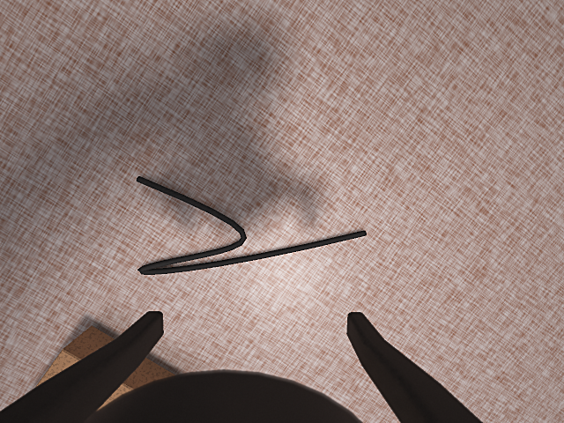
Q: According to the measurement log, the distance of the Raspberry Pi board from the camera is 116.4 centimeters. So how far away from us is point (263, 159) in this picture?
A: about 19.6 centimeters
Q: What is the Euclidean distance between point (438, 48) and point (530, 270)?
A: about 22.7 centimeters
